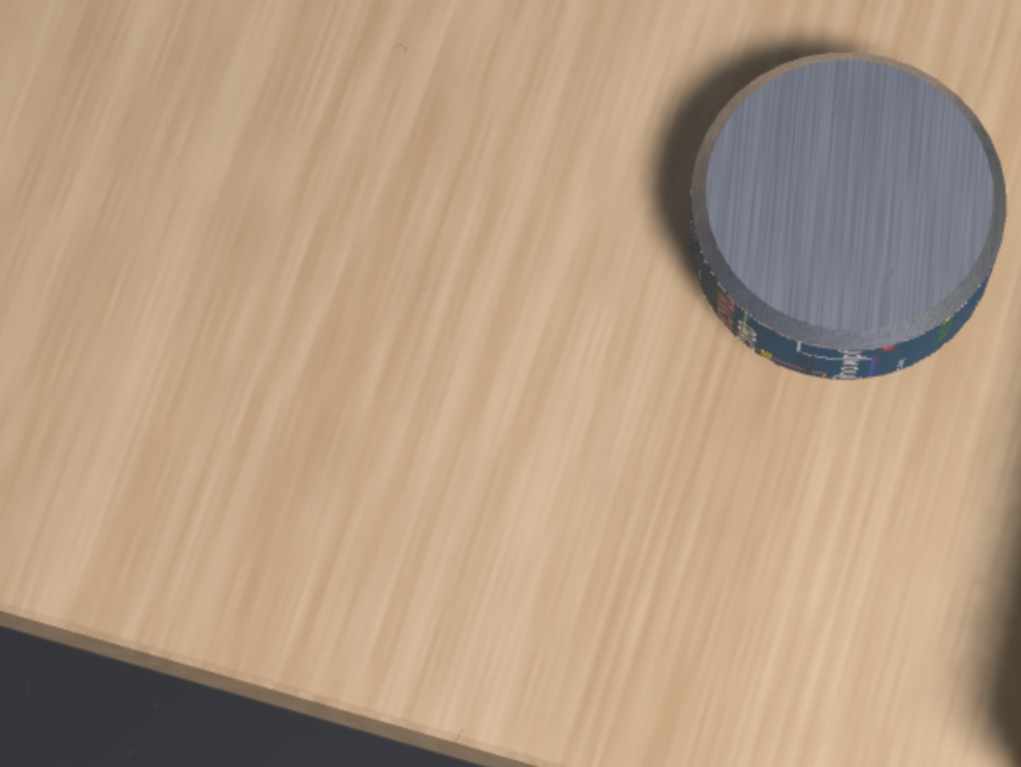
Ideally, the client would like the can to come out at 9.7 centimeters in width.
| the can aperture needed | 8.4 centimeters. |
